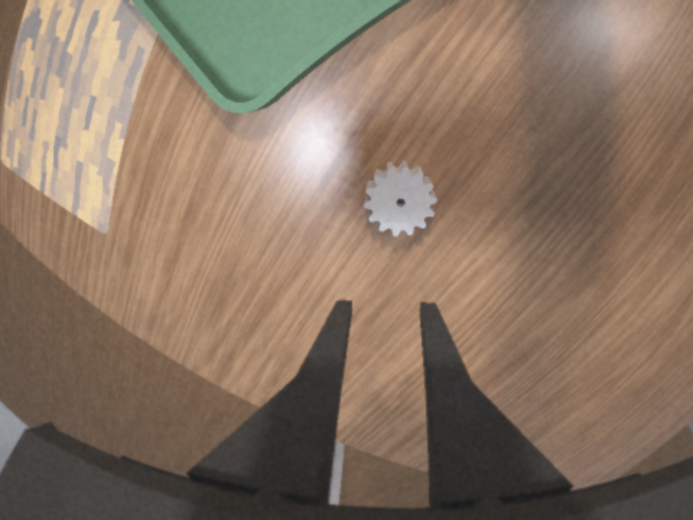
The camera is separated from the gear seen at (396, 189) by 8.7 in.
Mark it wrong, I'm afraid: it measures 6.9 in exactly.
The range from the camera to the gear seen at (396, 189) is 6.9 in.
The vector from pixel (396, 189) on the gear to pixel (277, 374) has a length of 7.1 in.
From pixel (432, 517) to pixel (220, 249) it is 8.5 in.
